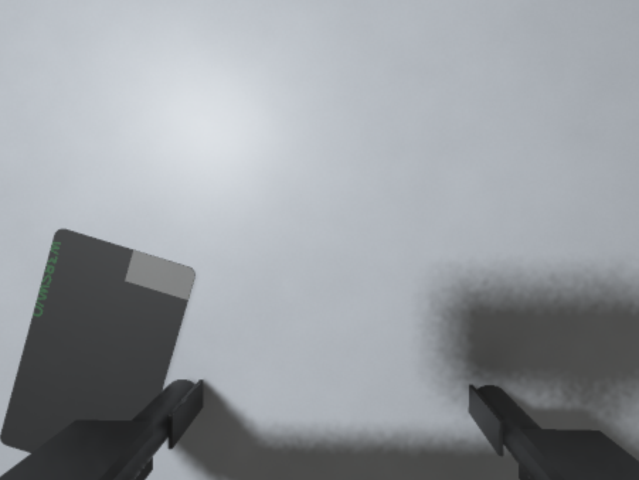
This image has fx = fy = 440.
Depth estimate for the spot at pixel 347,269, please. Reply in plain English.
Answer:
Measured from the camera, the spot at pixel 347,269 is 162 mm away.
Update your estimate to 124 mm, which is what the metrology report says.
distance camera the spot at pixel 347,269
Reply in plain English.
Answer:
The camera is separated from the spot at pixel 347,269 by 124 mm.
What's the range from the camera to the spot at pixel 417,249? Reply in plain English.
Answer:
The camera depth at the spot at pixel 417,249 is 123 mm.
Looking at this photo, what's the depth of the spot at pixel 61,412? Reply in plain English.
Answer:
The distance between the lens and the spot at pixel 61,412 is 130 mm.
